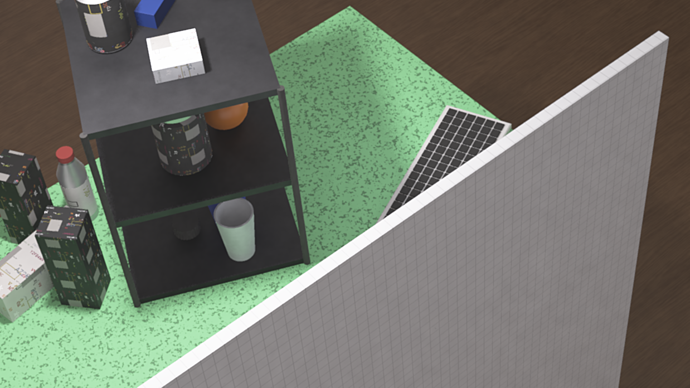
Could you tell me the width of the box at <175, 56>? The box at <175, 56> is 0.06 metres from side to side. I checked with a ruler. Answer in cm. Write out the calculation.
Actual span ≈ 6.0 cm (as stated)
So the width is 6.0 cm.
